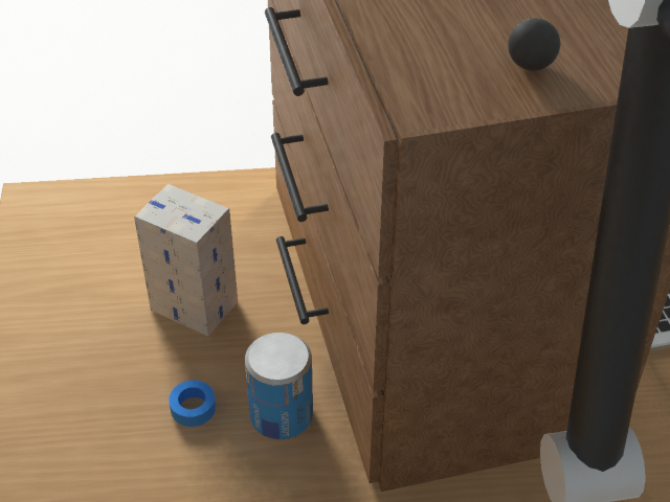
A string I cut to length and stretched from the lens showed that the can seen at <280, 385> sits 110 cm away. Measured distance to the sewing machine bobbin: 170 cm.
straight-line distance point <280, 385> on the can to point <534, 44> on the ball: 45.1 cm.
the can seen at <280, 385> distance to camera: 110 cm.
